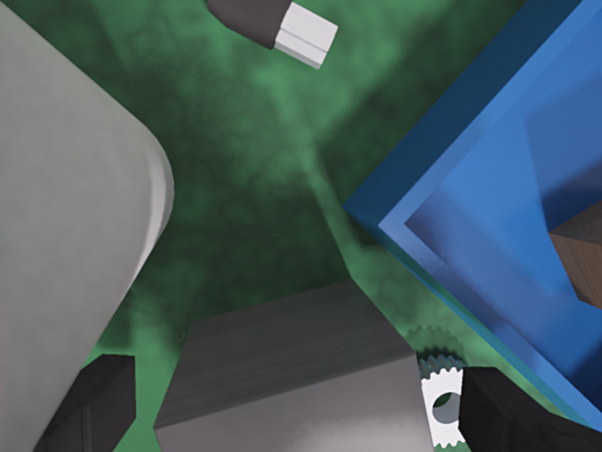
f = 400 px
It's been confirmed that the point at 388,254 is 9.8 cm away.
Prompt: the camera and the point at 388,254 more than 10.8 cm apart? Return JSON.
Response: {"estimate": false}

